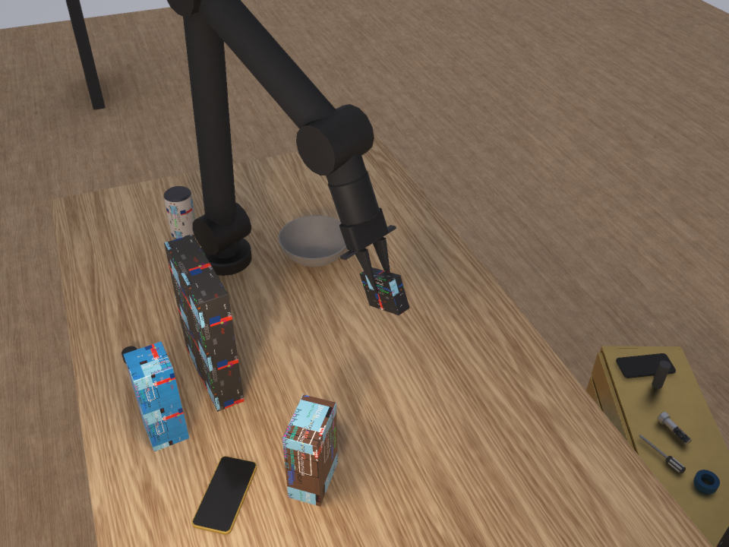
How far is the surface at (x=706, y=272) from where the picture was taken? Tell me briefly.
The camera sees the surface at (x=706, y=272) at a depth of 322cm.

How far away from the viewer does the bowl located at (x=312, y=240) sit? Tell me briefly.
The bowl located at (x=312, y=240) has a depth from the camera of 183cm.

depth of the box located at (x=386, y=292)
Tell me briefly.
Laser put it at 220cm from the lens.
Seen from the camera, the box located at (x=386, y=292) lies at a depth of 220cm.

